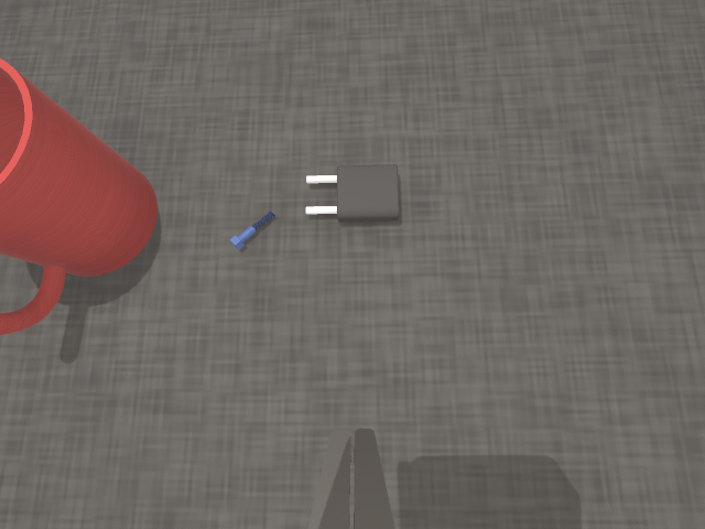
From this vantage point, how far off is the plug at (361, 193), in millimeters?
225
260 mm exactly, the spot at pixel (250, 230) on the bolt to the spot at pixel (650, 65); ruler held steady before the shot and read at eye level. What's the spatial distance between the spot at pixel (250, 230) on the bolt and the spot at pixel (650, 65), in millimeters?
260
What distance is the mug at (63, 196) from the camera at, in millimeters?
171
